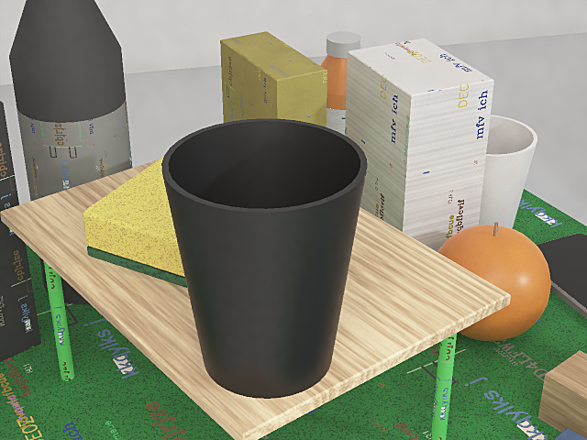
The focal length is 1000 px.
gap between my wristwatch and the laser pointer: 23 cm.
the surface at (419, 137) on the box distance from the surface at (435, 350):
15 cm
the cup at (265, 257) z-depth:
42 cm
